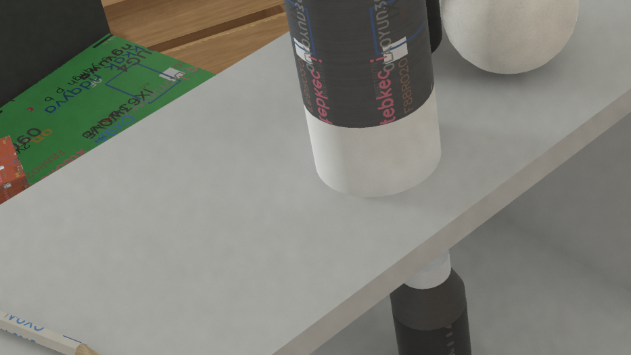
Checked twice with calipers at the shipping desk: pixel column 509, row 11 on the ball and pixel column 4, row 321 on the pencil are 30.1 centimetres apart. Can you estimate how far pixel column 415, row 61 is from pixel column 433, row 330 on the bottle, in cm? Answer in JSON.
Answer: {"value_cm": 25.6}
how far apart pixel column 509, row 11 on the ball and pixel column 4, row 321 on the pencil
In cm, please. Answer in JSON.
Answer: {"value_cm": 30.1}
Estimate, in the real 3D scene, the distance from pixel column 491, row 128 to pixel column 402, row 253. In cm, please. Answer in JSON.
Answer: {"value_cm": 10.4}
